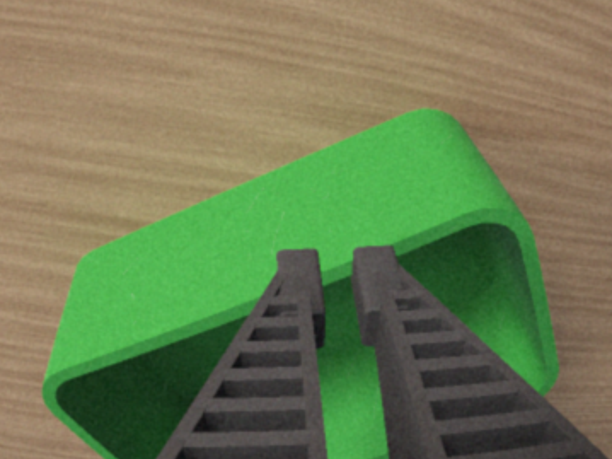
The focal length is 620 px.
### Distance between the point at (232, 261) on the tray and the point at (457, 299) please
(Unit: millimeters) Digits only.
90

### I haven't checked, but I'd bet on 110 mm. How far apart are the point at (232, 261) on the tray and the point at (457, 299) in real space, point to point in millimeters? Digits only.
90

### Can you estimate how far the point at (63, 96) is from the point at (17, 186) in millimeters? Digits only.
33

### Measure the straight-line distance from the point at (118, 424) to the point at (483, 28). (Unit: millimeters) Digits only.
151

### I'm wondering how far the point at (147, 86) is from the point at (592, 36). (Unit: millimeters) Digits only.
122

